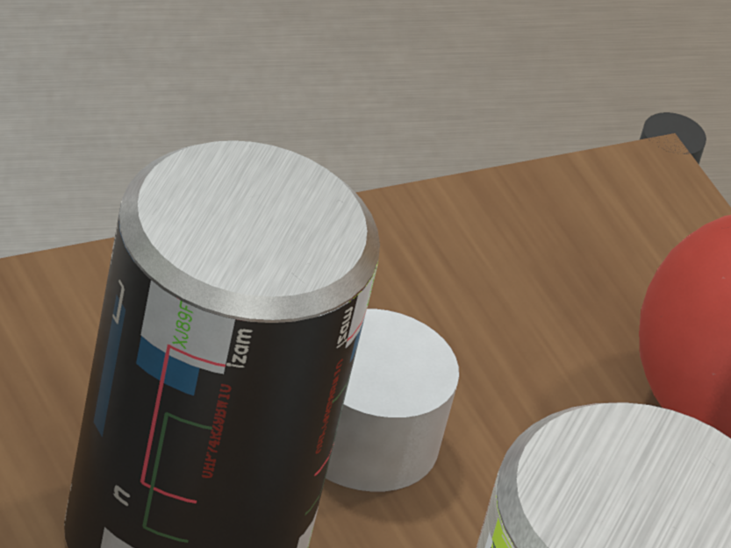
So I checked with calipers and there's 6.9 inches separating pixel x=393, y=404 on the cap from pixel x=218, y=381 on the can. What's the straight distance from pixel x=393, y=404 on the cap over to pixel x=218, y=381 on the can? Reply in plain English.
It comes to 6.9 inches.
